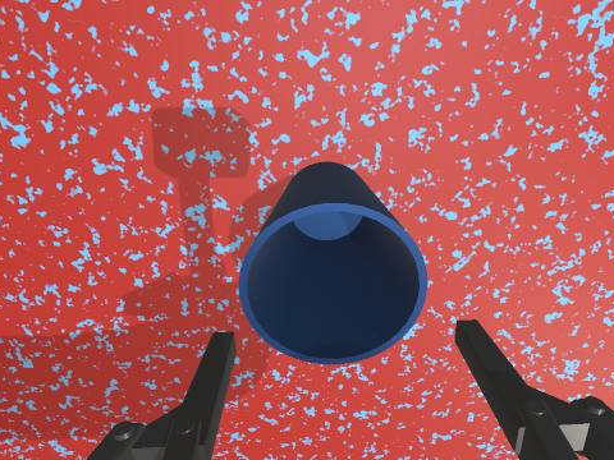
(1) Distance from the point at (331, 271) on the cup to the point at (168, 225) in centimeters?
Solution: roughly 9.9 centimeters
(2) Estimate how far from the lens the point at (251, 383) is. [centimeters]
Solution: 29 centimeters, roughly.
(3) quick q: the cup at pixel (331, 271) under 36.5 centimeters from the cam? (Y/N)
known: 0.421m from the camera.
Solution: N
